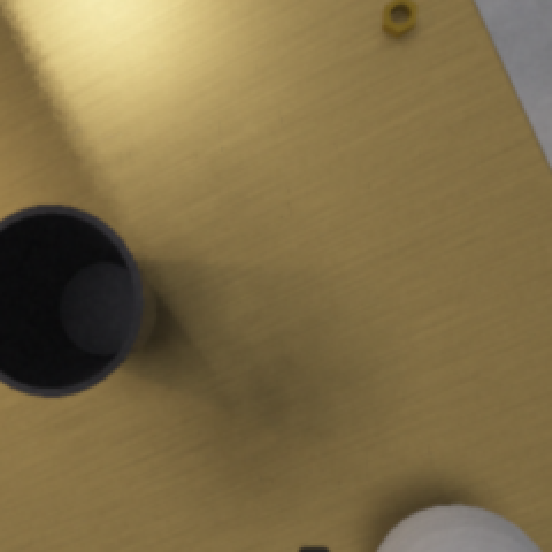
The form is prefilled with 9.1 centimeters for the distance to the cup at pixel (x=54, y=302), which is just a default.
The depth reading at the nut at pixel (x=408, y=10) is 33.3 centimeters.
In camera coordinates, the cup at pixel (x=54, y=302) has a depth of 31.9 centimeters.
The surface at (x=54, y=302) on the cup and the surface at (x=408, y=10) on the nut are 19.3 centimeters apart.
